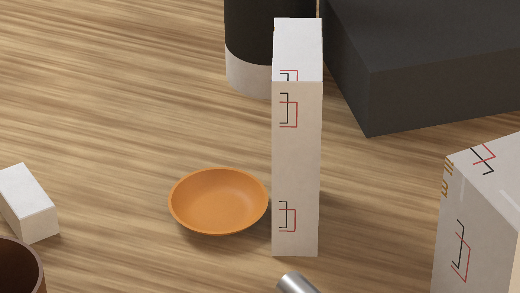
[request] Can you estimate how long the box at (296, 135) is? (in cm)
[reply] 19.8 cm
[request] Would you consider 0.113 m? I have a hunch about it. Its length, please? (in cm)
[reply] 19.8 cm
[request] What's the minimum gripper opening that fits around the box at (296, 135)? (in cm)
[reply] 3.8 cm
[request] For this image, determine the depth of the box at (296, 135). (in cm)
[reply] 95.3 cm
